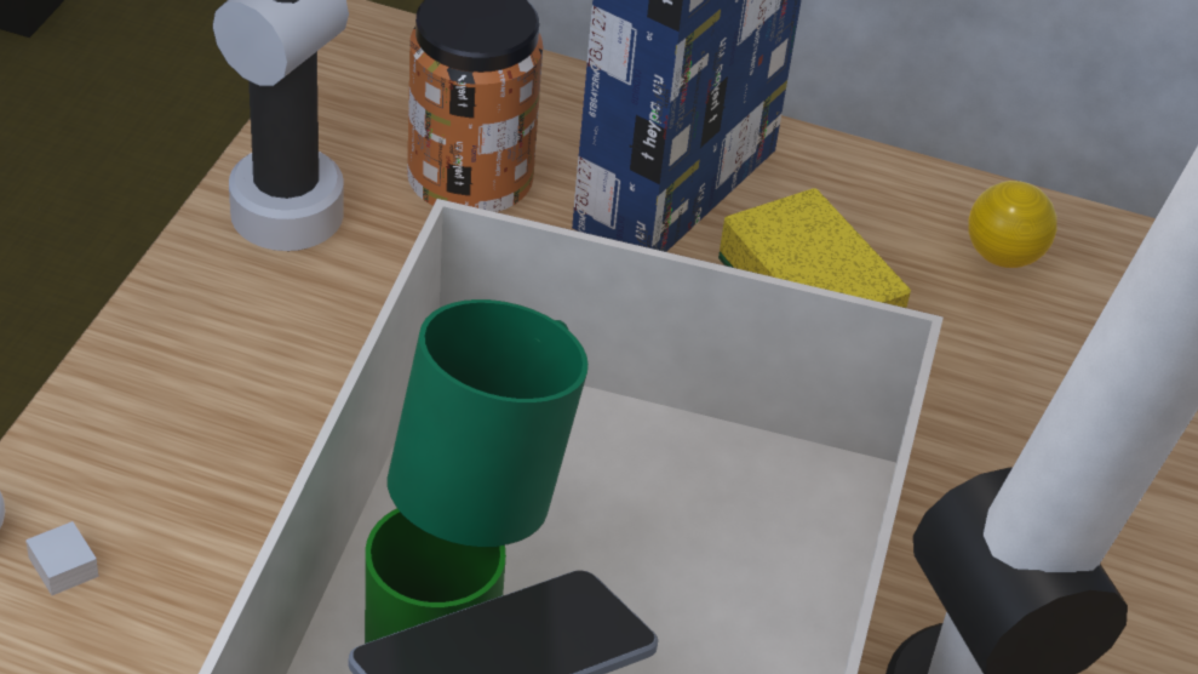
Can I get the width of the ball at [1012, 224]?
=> roughly 56mm
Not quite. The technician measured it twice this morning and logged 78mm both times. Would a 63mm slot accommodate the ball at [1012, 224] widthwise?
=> no
